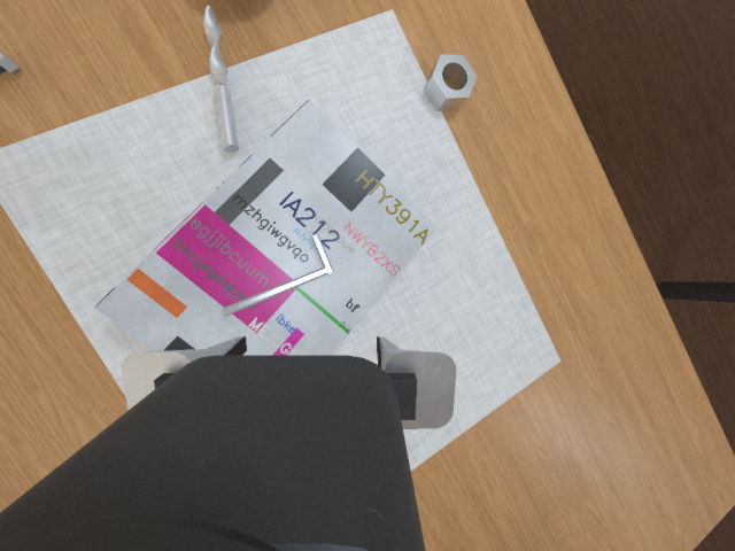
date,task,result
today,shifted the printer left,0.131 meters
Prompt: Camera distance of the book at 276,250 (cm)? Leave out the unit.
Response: 20.5

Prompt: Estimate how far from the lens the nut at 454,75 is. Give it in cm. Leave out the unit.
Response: 26.3

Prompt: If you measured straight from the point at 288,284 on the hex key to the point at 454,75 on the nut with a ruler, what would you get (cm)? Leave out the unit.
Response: 24.7

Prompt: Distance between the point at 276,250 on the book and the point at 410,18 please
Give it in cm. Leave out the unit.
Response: 25.7

